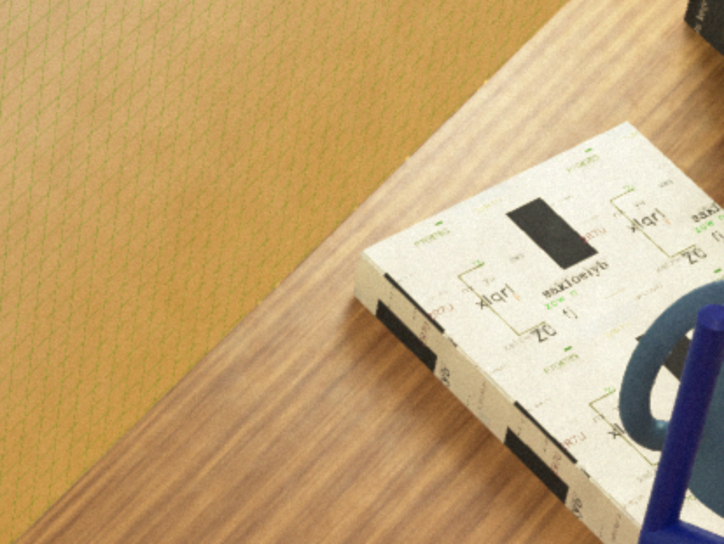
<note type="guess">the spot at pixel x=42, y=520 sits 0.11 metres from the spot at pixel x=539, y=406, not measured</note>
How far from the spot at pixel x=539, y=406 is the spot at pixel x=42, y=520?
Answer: about 0.2 metres
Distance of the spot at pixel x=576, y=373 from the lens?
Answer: about 1.74 metres
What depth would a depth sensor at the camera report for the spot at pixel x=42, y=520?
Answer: about 1.68 metres
